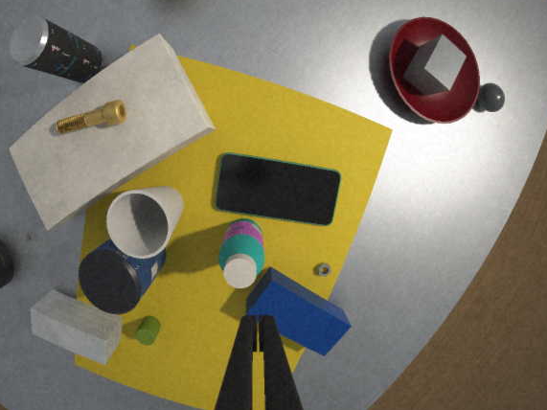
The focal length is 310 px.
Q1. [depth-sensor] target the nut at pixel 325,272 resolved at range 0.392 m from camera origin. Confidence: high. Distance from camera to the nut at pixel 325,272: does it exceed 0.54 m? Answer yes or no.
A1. No.

